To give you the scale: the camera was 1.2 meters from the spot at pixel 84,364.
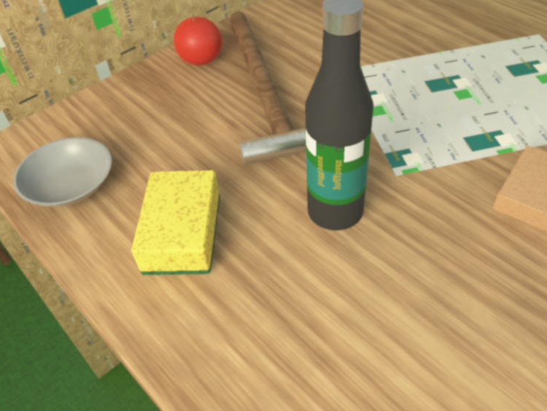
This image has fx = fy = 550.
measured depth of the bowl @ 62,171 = 0.523 meters
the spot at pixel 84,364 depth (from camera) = 1.2 meters
